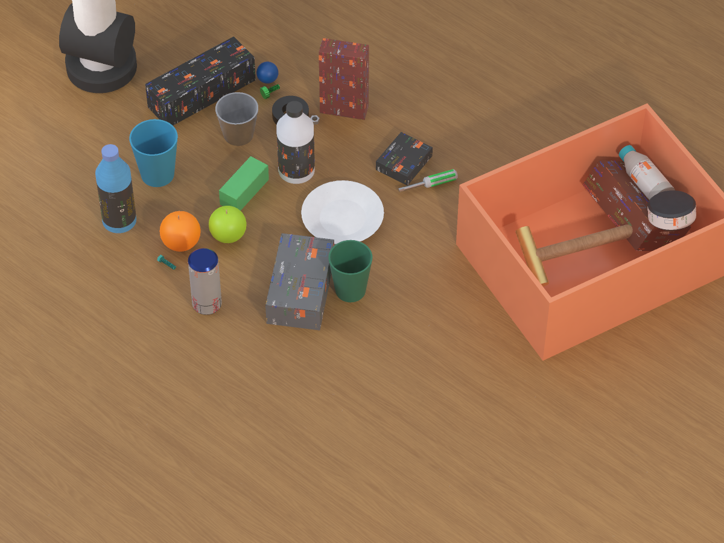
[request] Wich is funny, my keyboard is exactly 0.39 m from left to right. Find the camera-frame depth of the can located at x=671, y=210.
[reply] approximately 3.84 m
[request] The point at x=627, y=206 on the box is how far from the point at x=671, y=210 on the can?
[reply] approximately 0.11 m
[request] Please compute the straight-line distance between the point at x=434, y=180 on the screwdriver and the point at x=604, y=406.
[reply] approximately 0.57 m
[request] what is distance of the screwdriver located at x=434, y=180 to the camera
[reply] approximately 4.05 m
